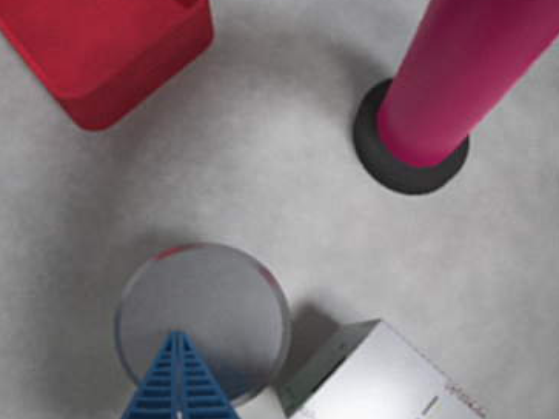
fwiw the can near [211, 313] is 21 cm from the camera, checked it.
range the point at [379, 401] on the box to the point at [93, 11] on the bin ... 46.3 cm
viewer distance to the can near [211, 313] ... 21 cm
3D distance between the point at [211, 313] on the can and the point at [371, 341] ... 8.9 cm
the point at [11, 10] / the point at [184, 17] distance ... 26.3 cm
